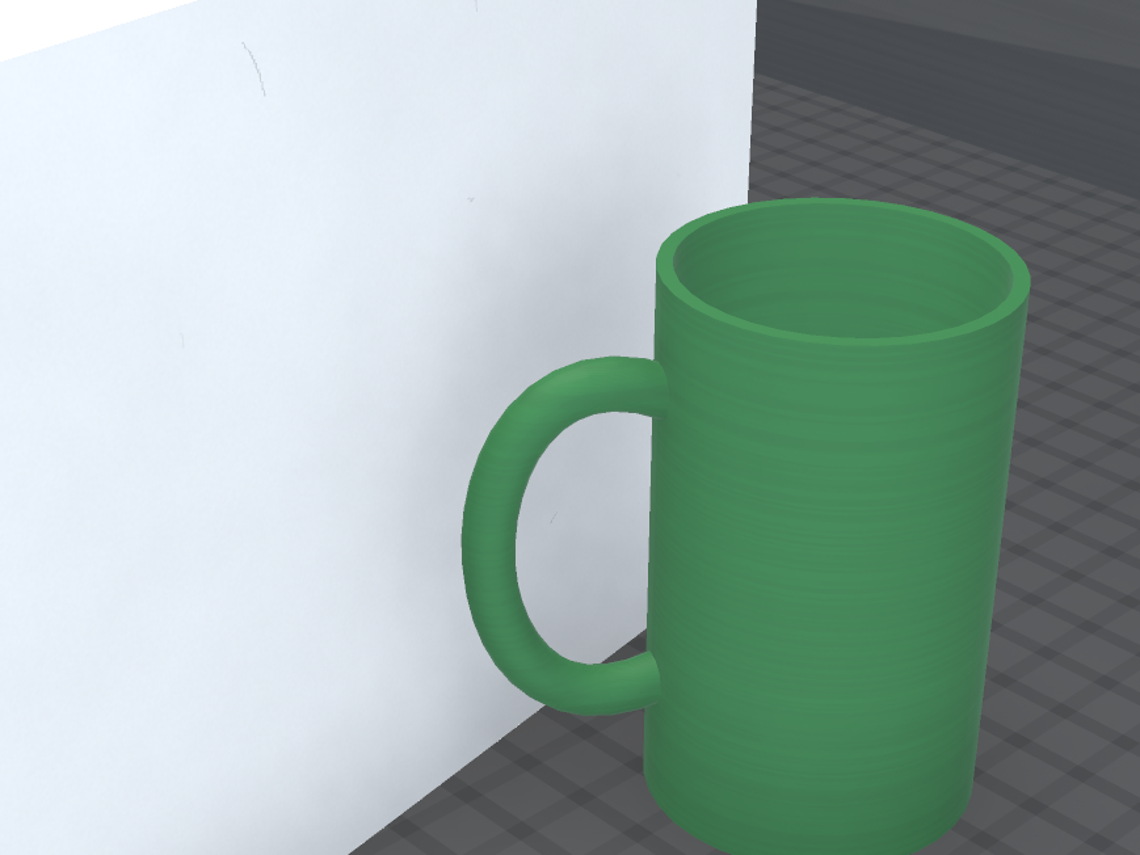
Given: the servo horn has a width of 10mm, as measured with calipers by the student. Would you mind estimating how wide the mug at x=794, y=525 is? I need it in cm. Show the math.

Distance: about 40.1 cm
Endpoints: (467, 492), (998, 553)
Size in pixels = sqrt((998 - 467)^2 + (553 - 492)^2) = 534 px
Focal length: about 2220 px
True size = distance * size in pixels / focal length = 40.1 * 534 / 2220 = 9.6 cm
